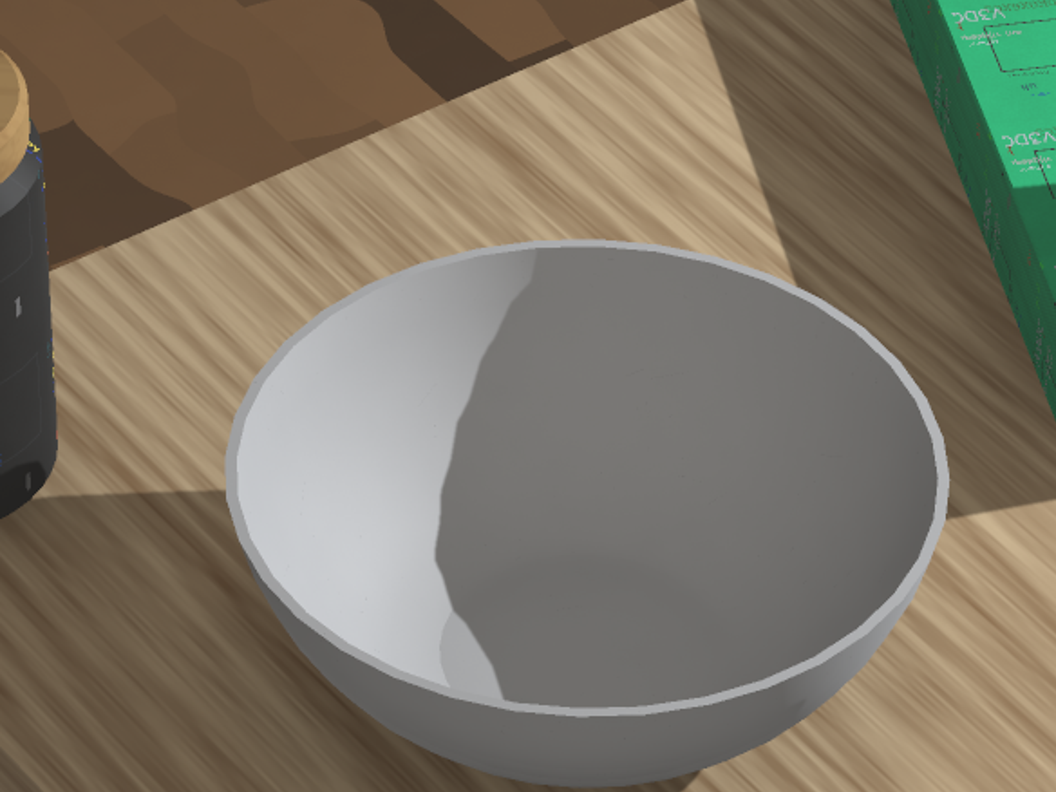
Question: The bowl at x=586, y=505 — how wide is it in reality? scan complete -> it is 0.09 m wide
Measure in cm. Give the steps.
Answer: Physical size = 9.0 cm (your figure)
There's nothing to calculate: the width is 9.0 cm.
